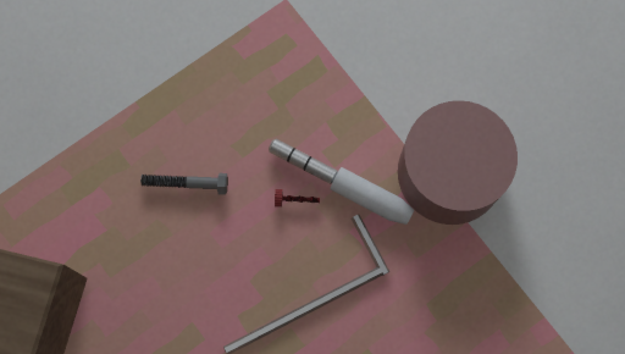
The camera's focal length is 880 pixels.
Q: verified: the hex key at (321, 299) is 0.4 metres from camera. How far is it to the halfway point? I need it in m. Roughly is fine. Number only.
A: 0.2
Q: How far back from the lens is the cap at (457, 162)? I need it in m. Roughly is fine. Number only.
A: 0.39
